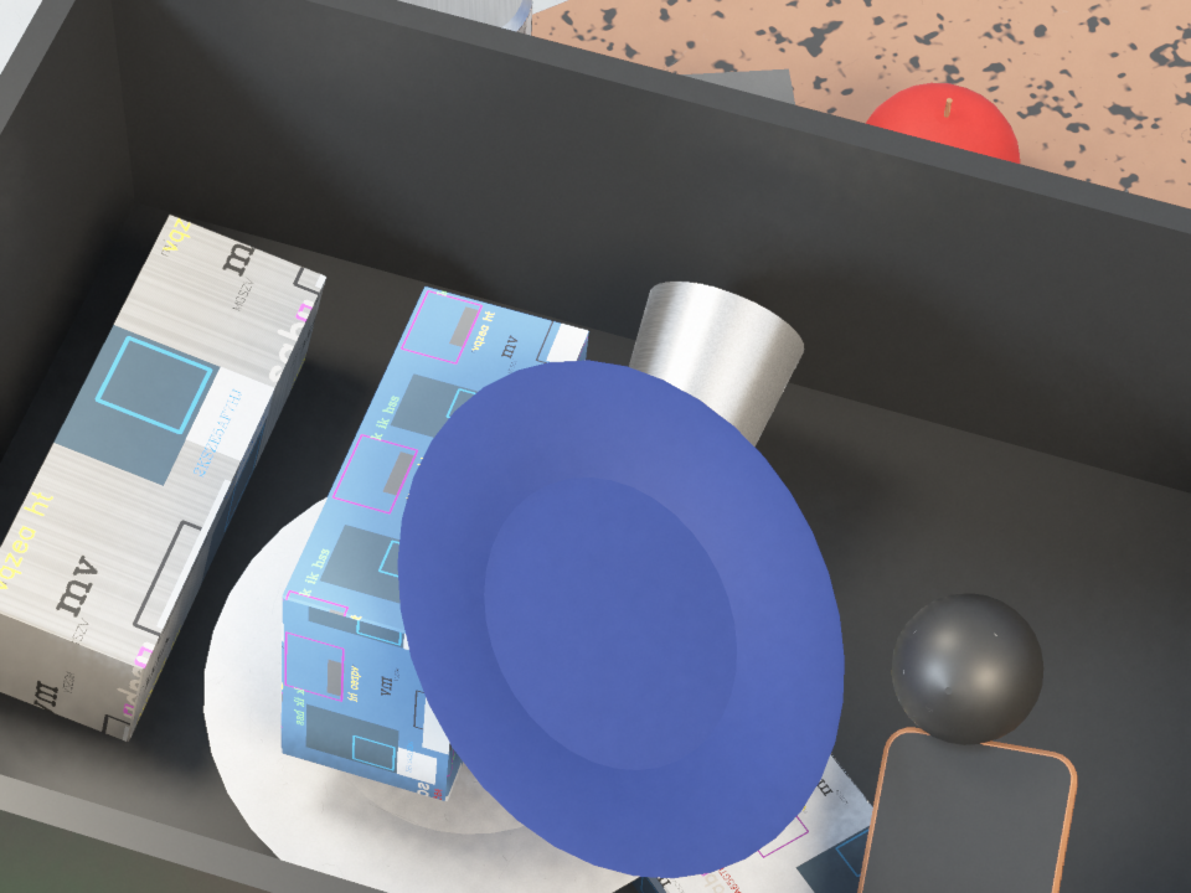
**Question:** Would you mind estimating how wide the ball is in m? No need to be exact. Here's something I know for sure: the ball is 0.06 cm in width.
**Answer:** That 0.06 cm doesn't fit this picture. I'd estimate 0.06 m.

